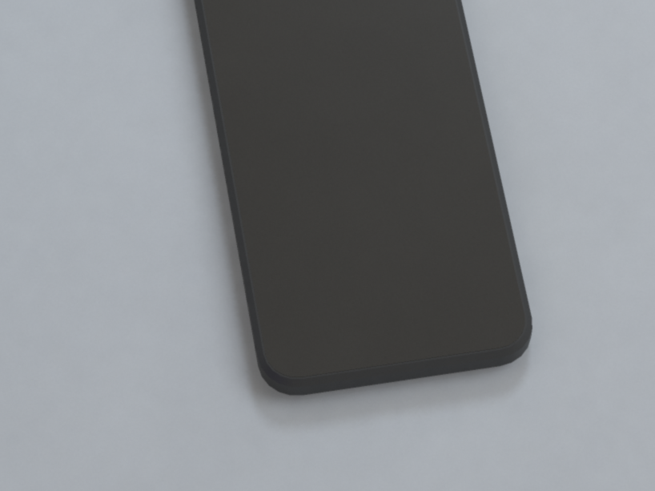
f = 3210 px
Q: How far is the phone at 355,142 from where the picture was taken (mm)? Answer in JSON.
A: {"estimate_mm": 856}
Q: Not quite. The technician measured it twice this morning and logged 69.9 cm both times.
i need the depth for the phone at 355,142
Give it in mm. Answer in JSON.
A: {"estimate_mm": 699}
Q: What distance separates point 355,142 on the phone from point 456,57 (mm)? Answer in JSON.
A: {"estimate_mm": 31}
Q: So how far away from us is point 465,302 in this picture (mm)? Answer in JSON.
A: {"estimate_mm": 680}
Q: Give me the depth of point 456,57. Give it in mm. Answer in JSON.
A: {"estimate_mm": 710}
